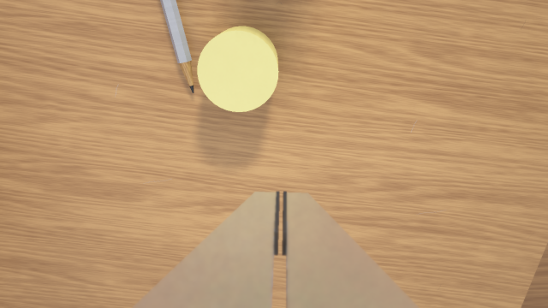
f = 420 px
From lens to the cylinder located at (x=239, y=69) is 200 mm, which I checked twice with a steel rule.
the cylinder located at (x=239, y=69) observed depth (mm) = 200
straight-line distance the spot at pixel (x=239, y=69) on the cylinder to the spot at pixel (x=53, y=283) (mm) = 204
